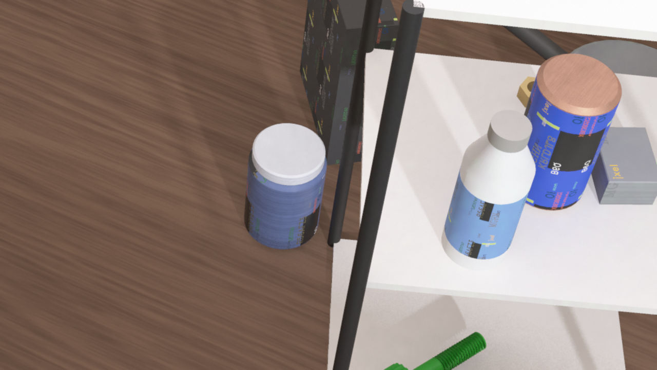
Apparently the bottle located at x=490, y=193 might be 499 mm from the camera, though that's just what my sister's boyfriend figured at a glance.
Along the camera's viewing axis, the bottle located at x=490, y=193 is 922 mm out.
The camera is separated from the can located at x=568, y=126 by 958 mm.
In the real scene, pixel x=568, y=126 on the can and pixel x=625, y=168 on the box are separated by 105 mm, point to point.
